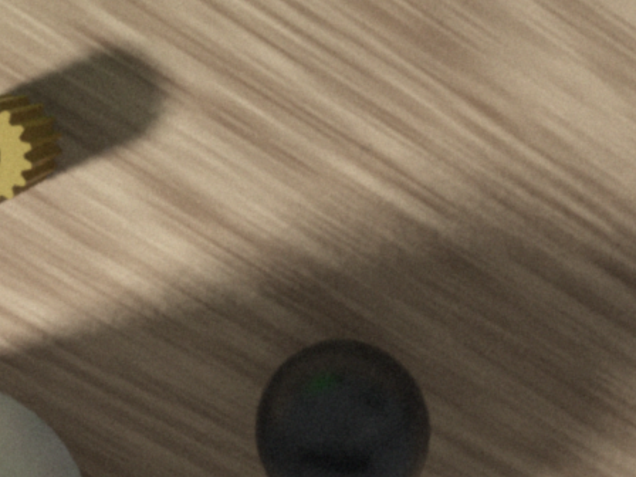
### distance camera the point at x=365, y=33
18.7 centimeters

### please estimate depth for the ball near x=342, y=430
16.9 centimeters

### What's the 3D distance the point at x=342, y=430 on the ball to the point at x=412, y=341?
4.6 centimeters

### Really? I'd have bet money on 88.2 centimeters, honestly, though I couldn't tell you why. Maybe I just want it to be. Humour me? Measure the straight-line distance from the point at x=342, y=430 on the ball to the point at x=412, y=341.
4.6 centimeters

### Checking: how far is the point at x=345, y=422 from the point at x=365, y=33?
9.3 centimeters

